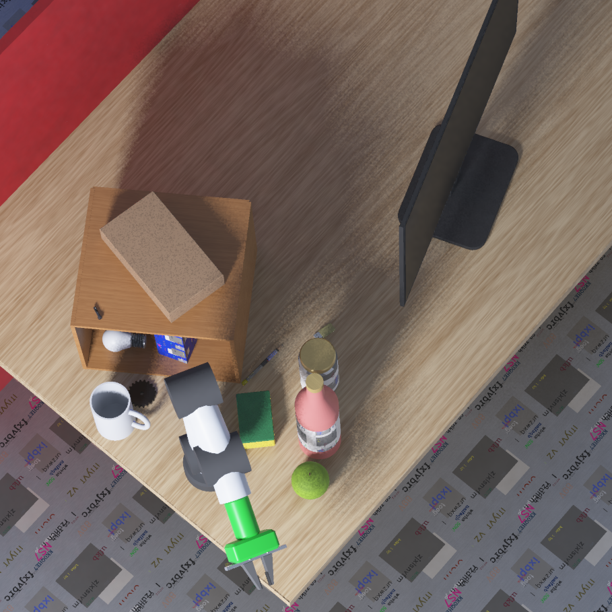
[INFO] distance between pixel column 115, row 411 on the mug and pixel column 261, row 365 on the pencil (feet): 0.9
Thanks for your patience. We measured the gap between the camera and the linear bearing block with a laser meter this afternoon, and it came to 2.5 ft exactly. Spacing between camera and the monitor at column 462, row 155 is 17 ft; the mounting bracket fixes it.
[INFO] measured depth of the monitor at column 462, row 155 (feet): 17
